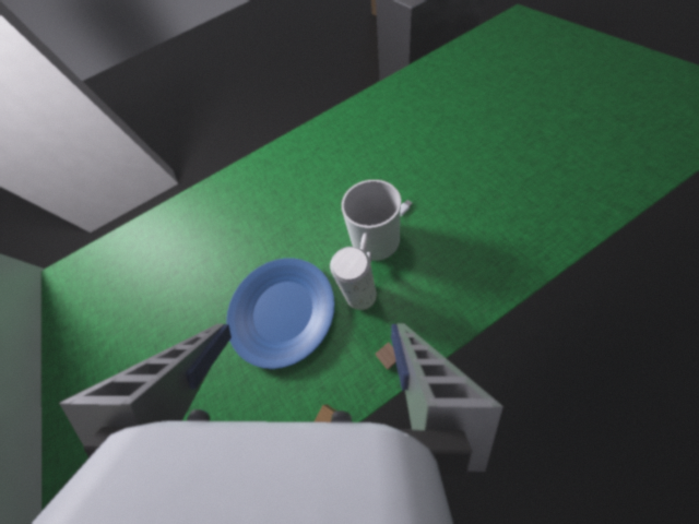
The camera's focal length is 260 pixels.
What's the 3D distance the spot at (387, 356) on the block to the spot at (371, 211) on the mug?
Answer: about 0.26 m
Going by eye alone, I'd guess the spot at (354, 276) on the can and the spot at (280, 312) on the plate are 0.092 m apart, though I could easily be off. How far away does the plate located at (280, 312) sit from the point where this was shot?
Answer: about 0.462 m
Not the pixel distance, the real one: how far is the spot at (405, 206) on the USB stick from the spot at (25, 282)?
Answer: about 0.826 m
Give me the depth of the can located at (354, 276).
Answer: about 0.328 m
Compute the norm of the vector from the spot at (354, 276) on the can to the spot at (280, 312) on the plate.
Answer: about 0.2 m
